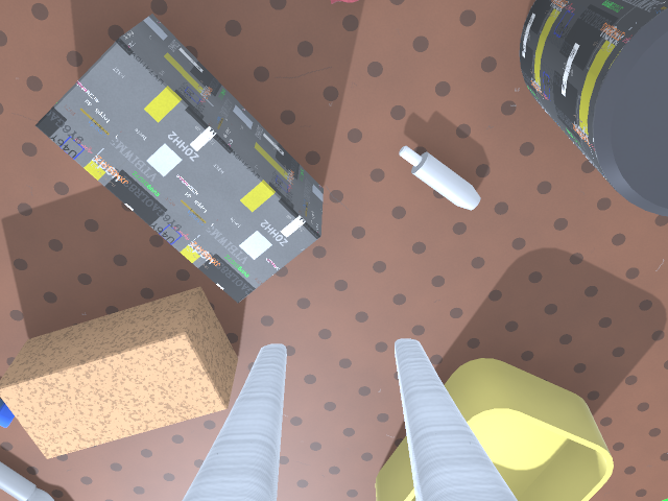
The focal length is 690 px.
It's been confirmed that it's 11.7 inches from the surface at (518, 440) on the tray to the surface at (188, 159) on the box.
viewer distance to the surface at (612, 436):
18.4 inches
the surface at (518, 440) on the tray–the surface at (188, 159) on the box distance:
11.7 inches
